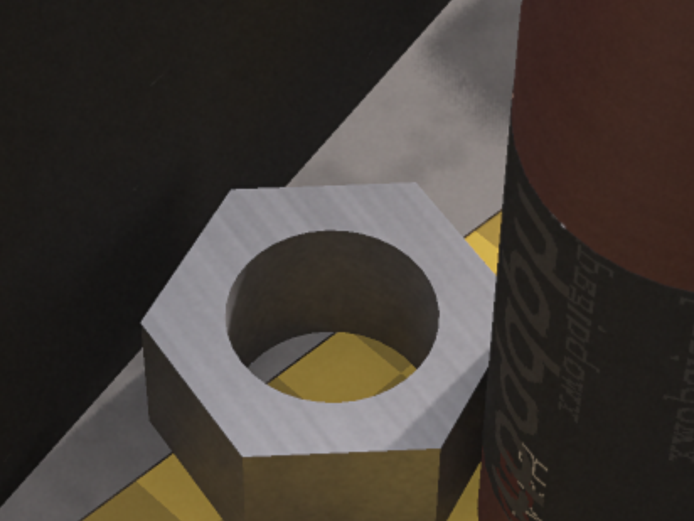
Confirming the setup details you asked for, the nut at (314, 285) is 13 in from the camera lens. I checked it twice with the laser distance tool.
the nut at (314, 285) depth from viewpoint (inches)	13
